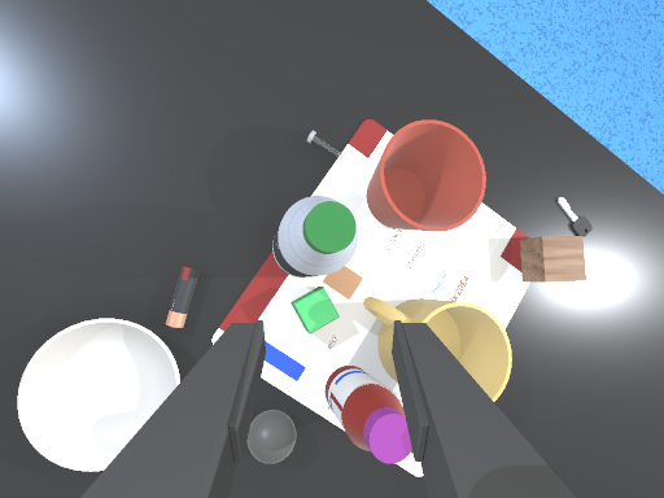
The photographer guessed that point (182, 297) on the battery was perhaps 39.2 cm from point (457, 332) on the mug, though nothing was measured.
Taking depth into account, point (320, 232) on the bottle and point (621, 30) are 181.8 cm apart.
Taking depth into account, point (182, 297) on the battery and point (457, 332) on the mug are 25.3 cm apart.
